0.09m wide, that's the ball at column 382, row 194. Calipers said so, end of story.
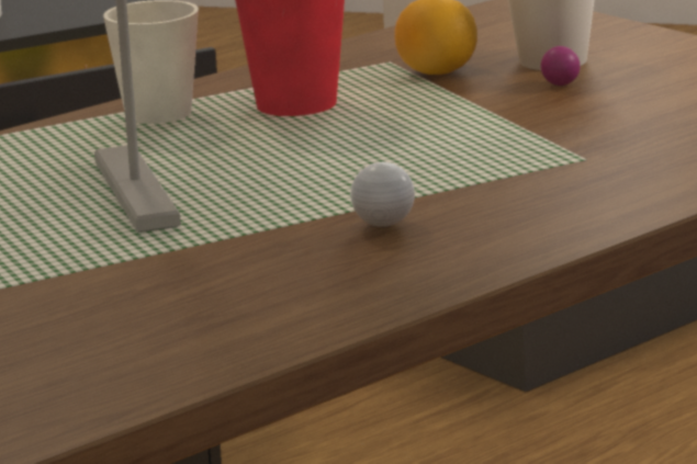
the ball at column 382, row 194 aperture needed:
0.09m
